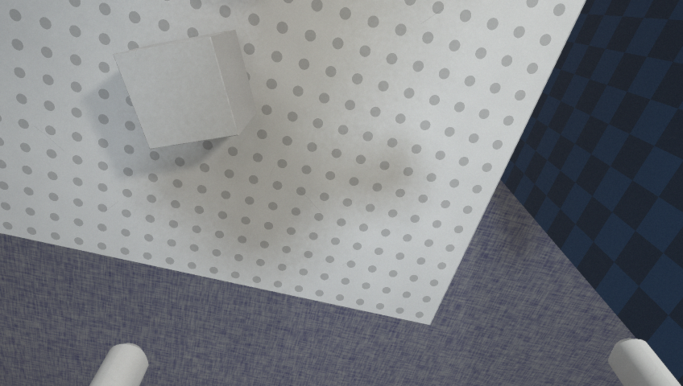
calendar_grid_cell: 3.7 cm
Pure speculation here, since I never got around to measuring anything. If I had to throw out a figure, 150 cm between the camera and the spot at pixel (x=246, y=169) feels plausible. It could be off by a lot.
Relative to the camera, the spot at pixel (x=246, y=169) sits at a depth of 31.8 cm.
